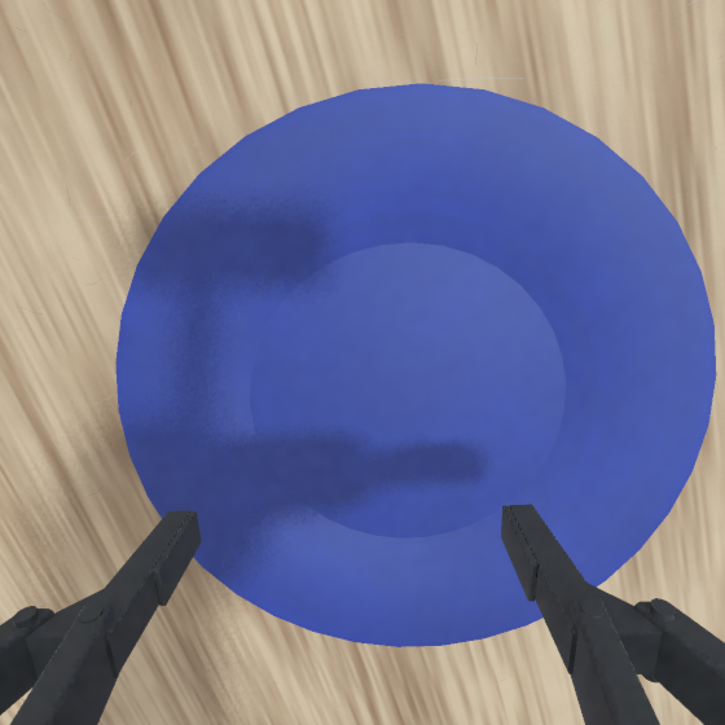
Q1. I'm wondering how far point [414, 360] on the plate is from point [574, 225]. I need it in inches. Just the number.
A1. 2.9

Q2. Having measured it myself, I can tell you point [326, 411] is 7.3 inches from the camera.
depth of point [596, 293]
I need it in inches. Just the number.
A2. 6.4

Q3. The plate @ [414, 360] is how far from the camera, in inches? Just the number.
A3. 7

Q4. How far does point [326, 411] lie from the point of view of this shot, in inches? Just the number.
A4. 7.3

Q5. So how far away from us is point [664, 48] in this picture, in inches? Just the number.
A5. 5.8

